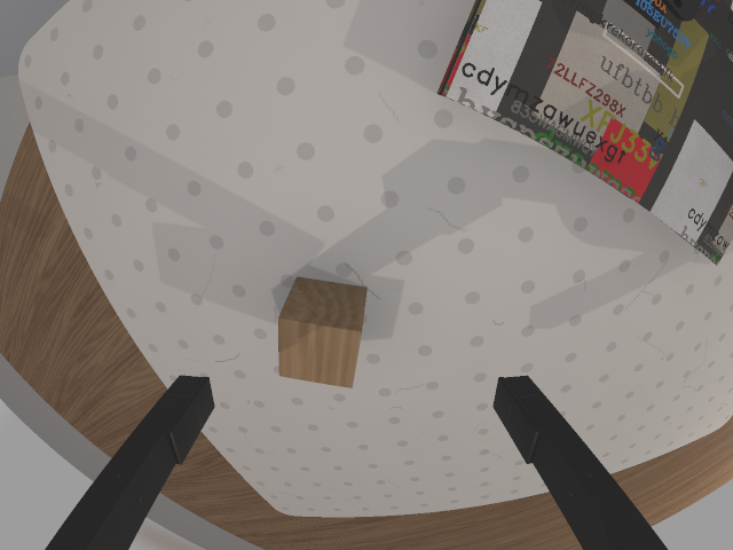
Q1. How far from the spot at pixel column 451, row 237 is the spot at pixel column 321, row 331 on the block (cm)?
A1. 6.1 centimetres.

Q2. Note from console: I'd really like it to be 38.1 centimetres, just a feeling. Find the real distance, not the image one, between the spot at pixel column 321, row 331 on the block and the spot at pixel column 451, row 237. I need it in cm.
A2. 6.1 centimetres.

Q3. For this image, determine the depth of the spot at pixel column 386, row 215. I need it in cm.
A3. 13.4 centimetres.

